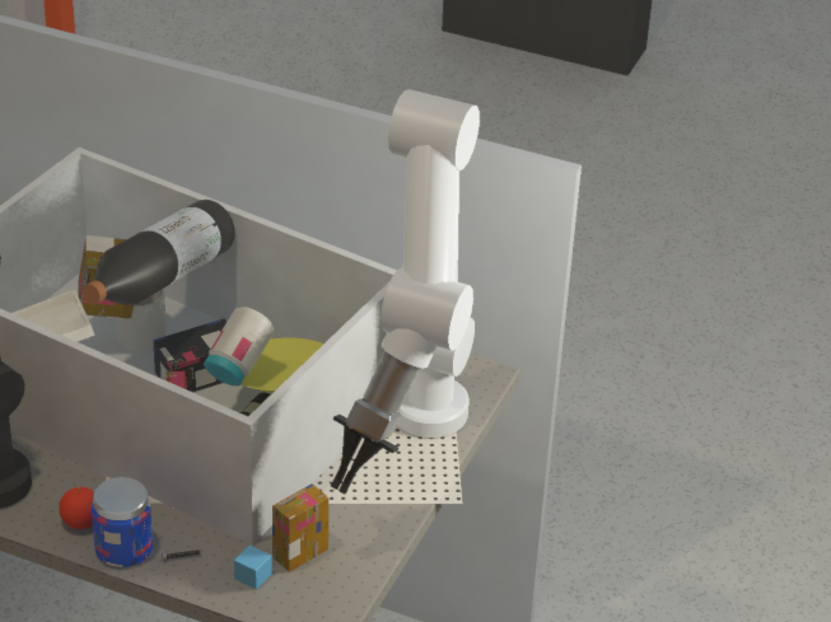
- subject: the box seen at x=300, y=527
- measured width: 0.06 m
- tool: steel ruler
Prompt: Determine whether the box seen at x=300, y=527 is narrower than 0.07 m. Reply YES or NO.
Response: YES

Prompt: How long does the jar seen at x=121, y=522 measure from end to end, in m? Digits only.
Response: 0.09

